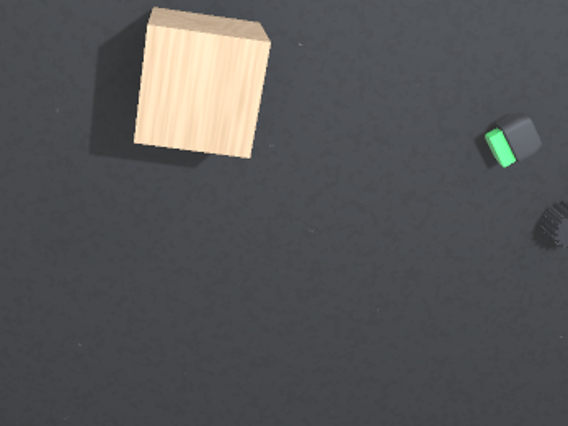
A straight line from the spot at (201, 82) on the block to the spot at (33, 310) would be 21.7 cm long.
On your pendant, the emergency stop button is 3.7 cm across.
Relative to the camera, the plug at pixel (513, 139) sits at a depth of 44.7 cm.
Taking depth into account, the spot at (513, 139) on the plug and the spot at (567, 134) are 4.5 cm apart.
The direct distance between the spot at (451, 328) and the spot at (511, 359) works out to 5.4 cm.
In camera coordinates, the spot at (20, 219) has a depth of 44.7 cm.
